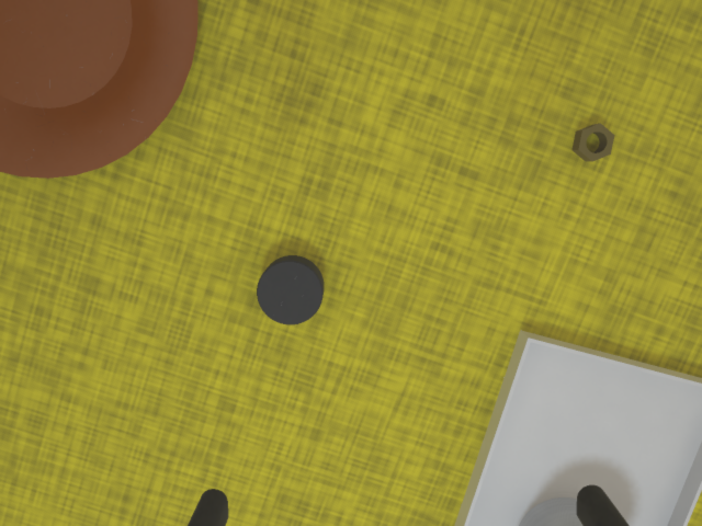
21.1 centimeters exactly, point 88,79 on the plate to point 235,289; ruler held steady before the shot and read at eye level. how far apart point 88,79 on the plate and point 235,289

21.1 centimeters

